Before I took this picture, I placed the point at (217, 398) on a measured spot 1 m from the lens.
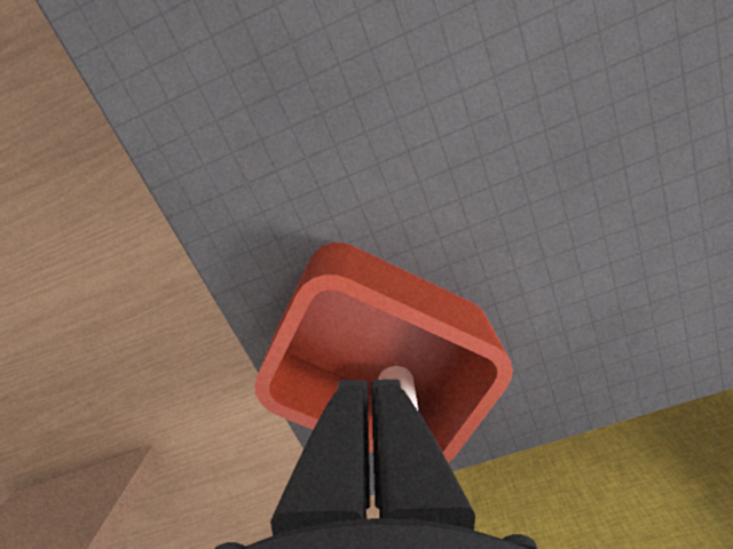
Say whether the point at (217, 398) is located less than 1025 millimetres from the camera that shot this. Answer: Yep
